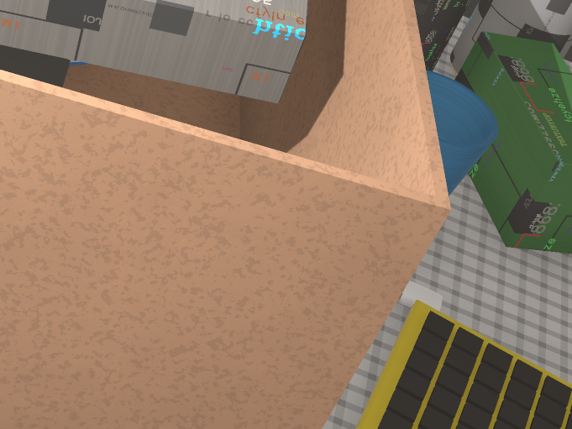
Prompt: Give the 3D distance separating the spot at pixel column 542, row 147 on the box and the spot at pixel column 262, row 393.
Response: 368 millimeters

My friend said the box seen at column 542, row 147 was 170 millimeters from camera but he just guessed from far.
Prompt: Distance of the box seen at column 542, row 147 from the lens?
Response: 965 millimeters

